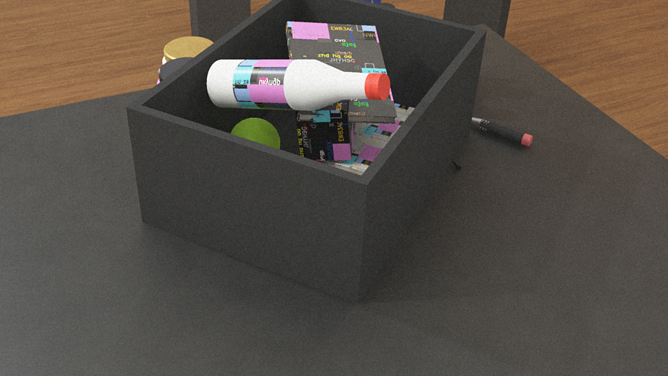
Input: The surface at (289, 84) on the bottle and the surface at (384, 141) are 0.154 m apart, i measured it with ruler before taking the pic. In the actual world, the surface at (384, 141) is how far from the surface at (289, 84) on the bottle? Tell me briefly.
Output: Straight line: 0.154 m.
